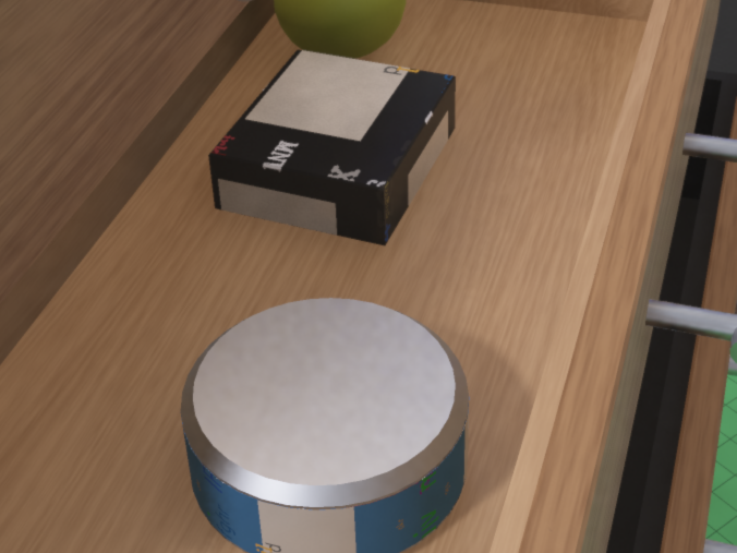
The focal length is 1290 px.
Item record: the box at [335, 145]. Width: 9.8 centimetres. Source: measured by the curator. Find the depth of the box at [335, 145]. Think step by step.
Physical size = 9.8 cm, as given
Edges: (237, 121), (433, 164)
Size in pixels = √((433 − 237)² + (164 − 121)²) = 201 px
Depth = focal length × physical size ÷ size in pixels = 1290 × 9.8 ÷ 201 = 62.9 cm
